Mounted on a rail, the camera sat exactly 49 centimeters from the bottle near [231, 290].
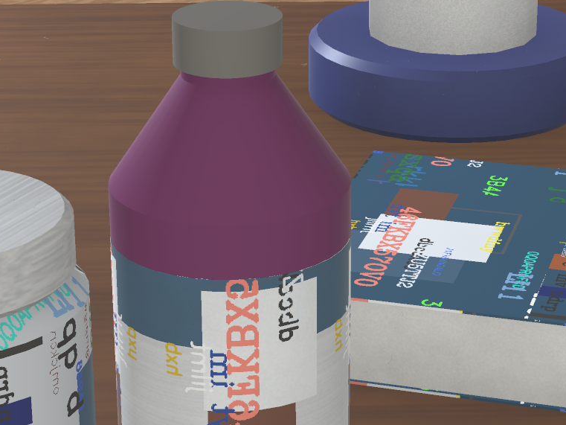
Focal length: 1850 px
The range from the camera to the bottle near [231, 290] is 49 centimeters.
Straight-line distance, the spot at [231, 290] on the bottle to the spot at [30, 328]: 10.3 centimeters.
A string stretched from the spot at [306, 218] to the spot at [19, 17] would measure 59.6 centimeters.
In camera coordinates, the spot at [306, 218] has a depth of 49 centimeters.
